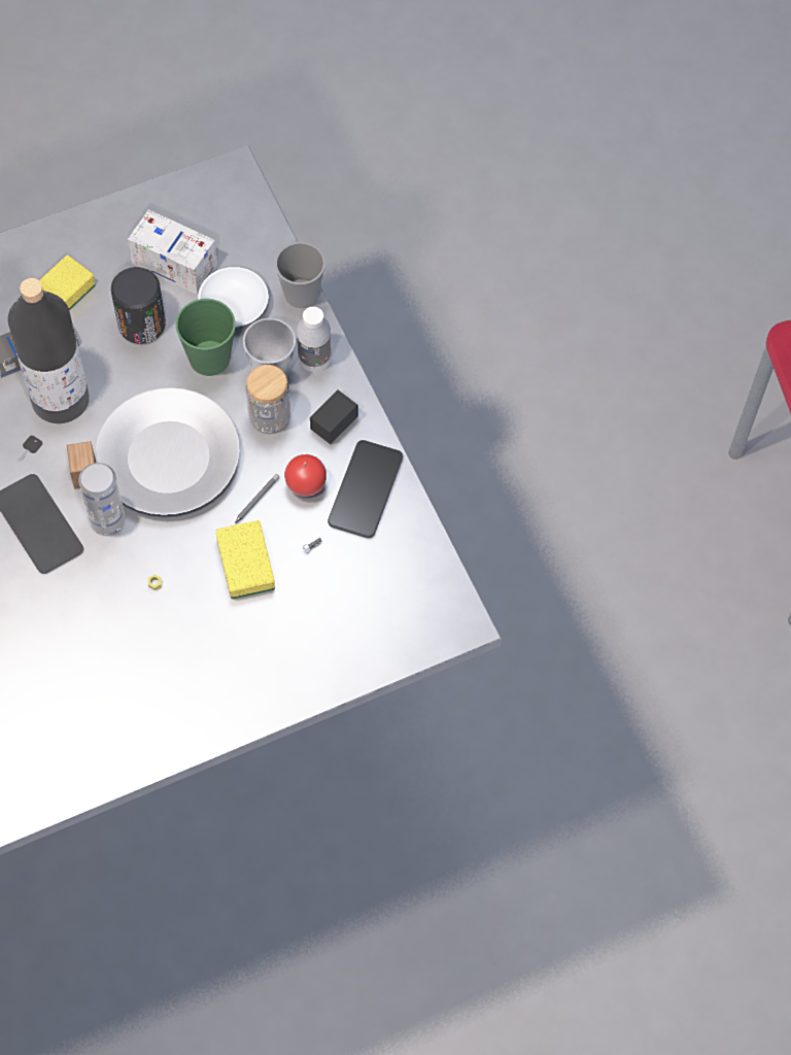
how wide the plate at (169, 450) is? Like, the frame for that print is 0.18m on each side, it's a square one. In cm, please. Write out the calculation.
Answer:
Depth ≈ 304.3 cm
Edges: (117, 483), (225, 412)
Span in pixels = √((225 - 117)² + (483 - 412)²) = 129 px
Focal length ≈ 2040 px
True span = depth × span in pixels / focal length = 304.3 × 129 / 2040 = 19.2 cm
